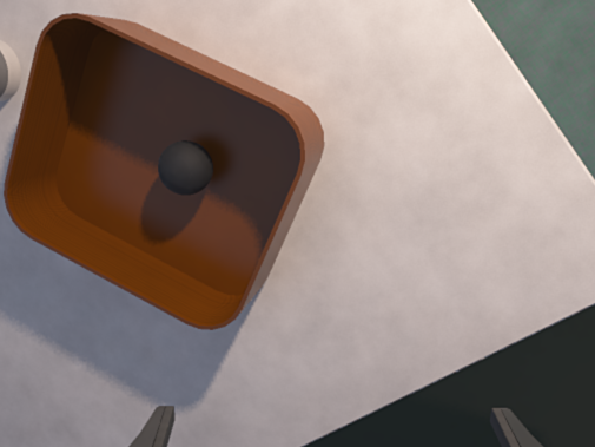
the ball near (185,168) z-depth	16 in
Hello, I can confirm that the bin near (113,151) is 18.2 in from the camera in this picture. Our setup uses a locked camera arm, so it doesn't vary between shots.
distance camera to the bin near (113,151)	18.2 in
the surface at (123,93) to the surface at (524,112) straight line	12.2 in
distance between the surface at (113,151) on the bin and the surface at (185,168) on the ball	3.8 in
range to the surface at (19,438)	23.2 in
